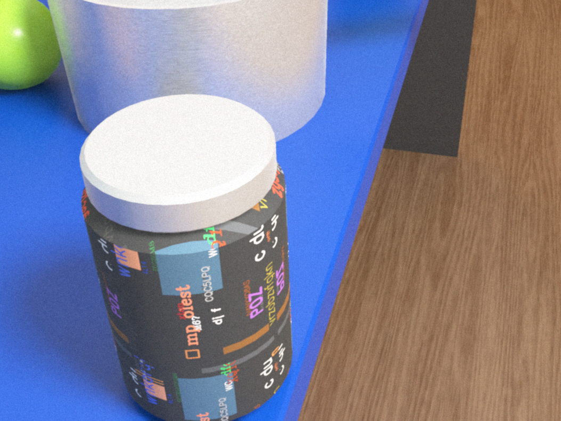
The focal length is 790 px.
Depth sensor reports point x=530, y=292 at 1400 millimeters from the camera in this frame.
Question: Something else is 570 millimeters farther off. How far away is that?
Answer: 1970 millimeters.

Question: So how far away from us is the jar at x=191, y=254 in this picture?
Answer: About 220 millimeters.

